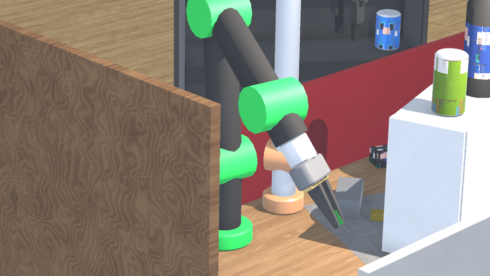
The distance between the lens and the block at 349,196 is 3.15 m.
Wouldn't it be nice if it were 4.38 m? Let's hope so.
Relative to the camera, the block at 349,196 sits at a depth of 3.15 m.
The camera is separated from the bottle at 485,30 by 2.97 m.
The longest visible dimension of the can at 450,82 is 0.13 m.
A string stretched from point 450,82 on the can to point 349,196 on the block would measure 0.4 m.
